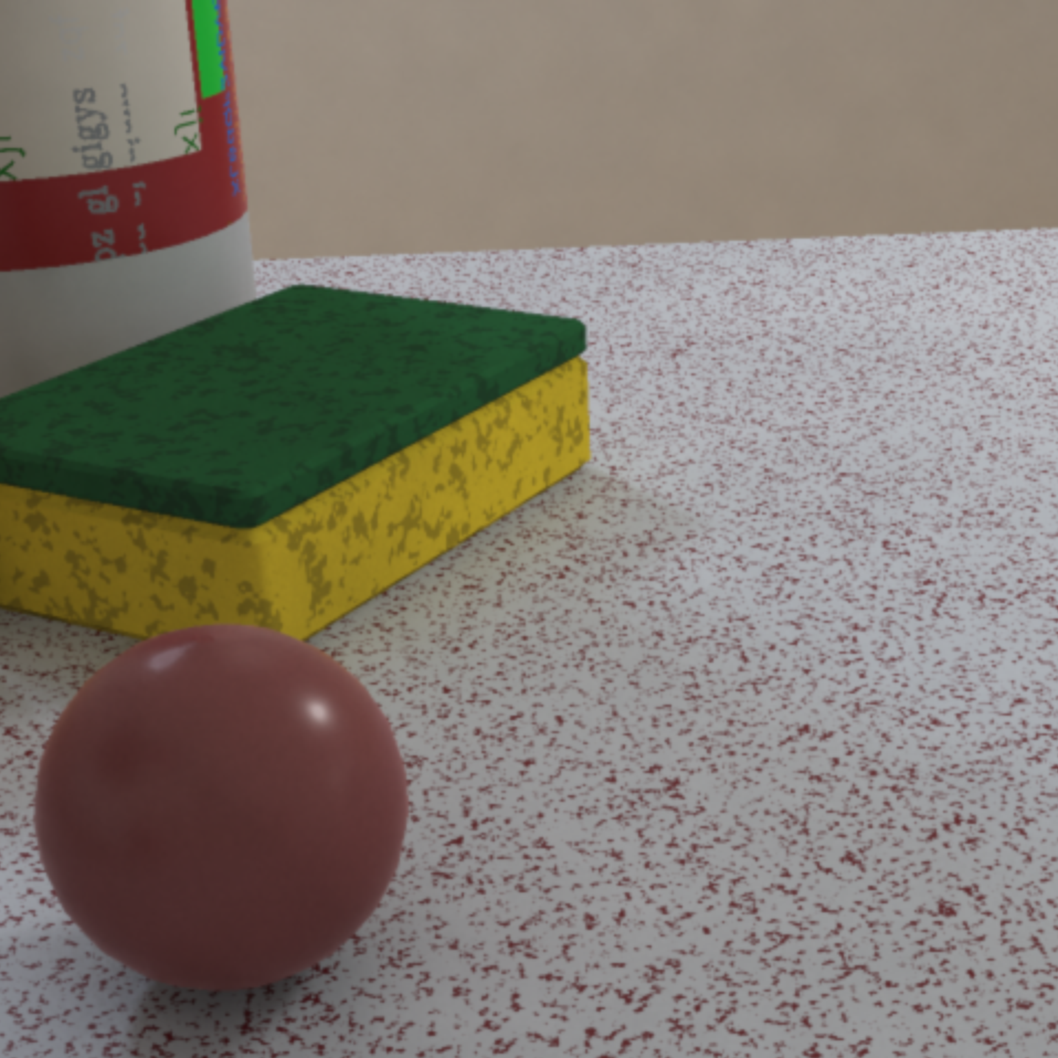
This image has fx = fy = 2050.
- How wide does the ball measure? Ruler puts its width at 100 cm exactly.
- It looks closer to 3.8 cm, so I'd double-check that 100 cm.
